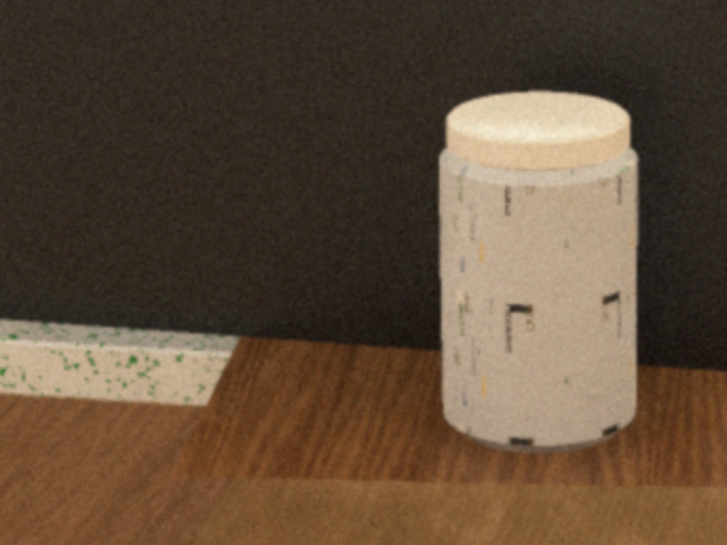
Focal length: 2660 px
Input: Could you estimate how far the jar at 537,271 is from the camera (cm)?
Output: 115.4
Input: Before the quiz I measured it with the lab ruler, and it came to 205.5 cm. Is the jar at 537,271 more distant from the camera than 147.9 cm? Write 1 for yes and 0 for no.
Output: 1
